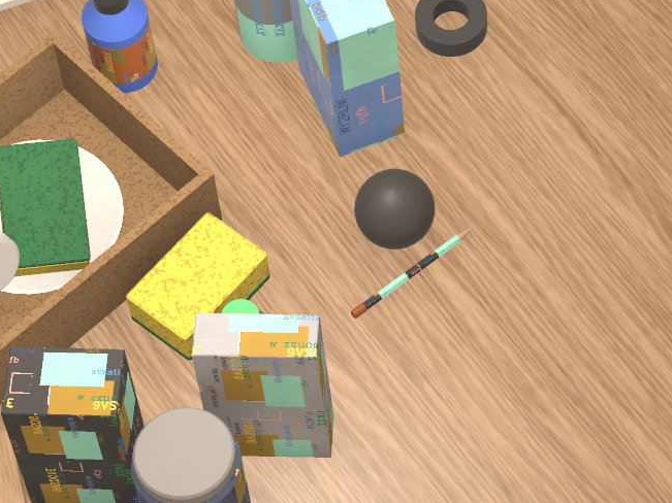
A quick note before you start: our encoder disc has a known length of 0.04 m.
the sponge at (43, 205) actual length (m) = 0.11
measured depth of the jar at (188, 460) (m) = 2.37
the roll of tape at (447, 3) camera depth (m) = 2.73
